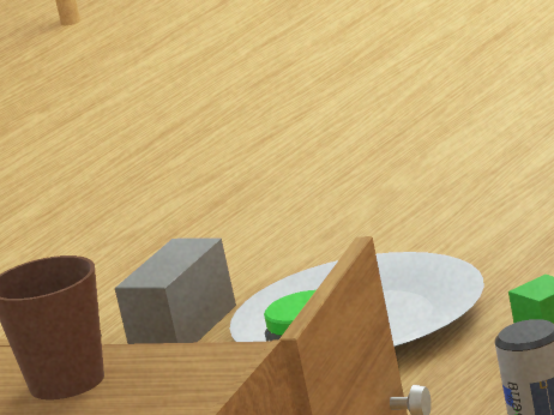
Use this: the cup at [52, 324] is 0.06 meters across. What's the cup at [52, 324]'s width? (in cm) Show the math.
Real span ≈ 6.0 cm (given)
There's nothing to calculate: the width is 6.0 cm.
